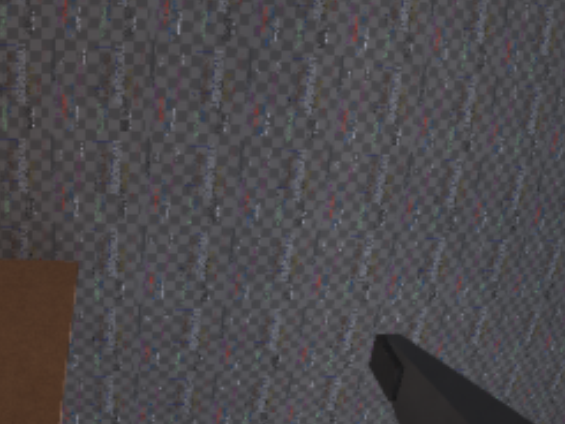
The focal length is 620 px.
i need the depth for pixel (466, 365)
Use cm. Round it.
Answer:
about 144 cm
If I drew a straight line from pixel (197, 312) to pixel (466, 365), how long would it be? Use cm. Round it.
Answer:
about 69 cm
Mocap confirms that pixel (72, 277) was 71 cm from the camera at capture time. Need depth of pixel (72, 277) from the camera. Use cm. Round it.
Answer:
71 cm
